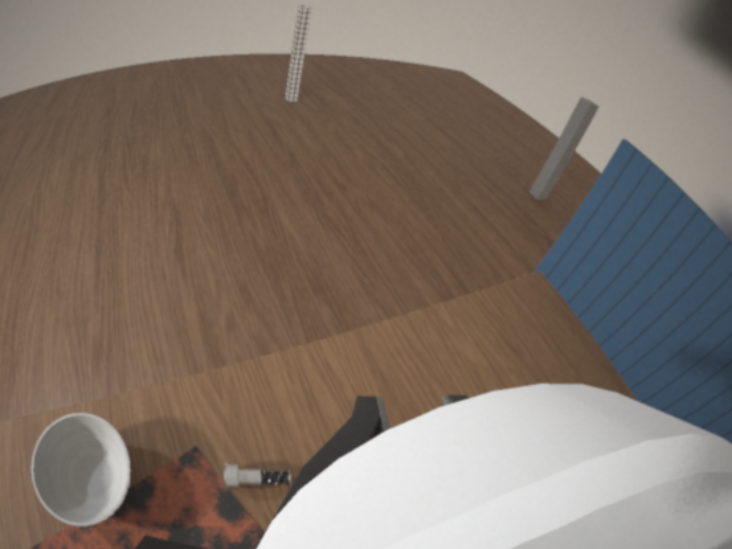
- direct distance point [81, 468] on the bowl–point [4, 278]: 1613 mm
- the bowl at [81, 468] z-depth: 298 mm
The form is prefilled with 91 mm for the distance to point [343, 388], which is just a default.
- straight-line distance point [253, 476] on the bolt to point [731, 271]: 731 mm
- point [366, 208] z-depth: 2019 mm
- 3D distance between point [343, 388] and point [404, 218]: 1649 mm
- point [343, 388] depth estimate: 470 mm
